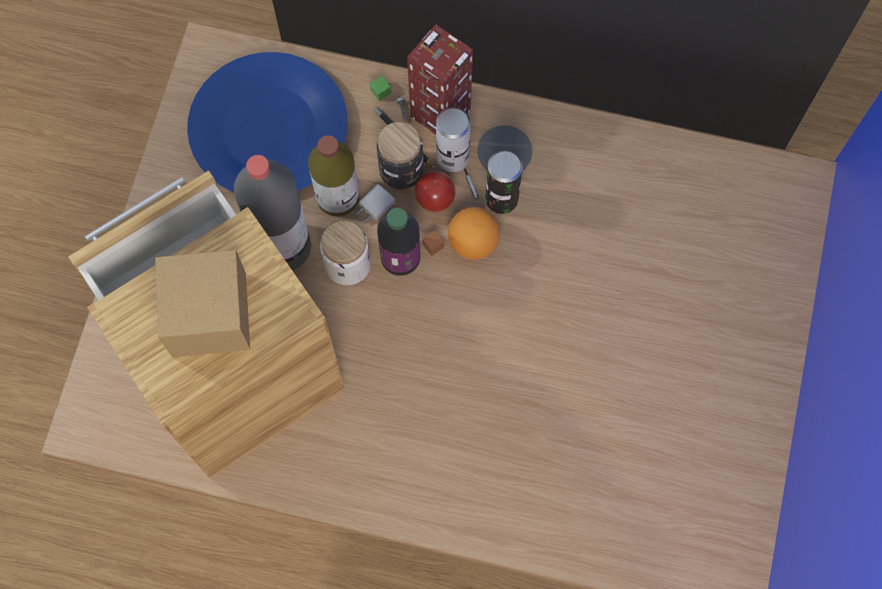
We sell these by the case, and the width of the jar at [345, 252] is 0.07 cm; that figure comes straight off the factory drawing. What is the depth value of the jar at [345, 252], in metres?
Depth: 1.99 m.
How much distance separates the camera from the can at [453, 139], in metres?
Depth: 2.03 m.
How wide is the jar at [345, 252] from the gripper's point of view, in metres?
It looks closer to 0.07 m, so I'd double-check that 0.07 cm.
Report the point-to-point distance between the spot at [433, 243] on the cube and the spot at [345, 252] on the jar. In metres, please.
Looks like 0.16 m.
